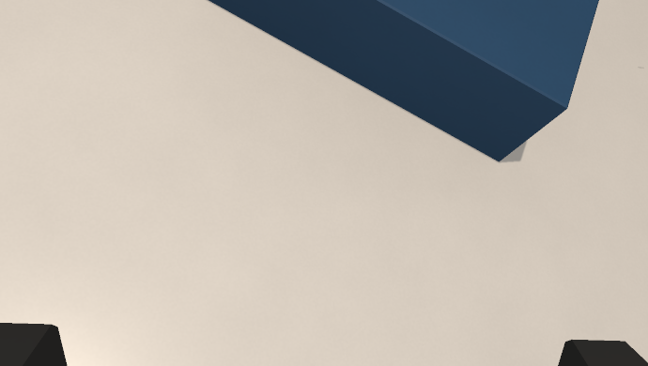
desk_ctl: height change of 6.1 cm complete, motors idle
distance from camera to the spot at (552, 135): 22.4 cm
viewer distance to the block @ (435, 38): 18 cm
